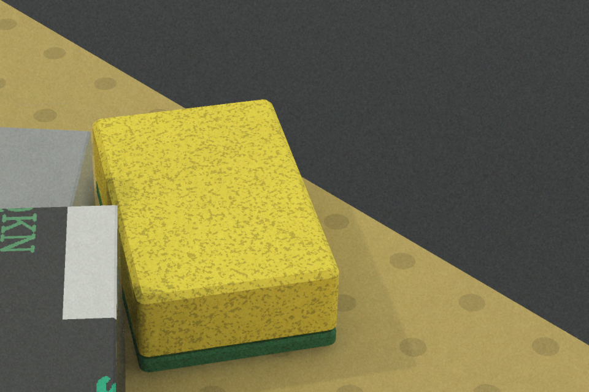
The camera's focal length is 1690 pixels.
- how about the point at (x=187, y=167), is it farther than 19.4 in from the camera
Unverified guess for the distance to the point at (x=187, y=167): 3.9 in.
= Yes
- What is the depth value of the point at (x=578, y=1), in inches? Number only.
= 99.8
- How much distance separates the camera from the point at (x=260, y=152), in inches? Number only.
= 23.6
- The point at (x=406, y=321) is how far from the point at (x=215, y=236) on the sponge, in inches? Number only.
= 2.9
